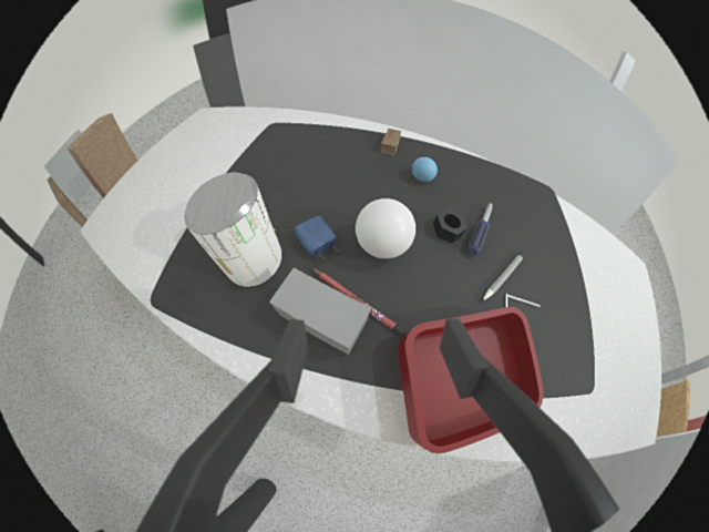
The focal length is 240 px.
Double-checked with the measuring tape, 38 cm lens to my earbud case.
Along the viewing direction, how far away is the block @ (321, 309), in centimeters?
20.5
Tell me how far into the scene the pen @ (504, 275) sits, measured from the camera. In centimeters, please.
26.6
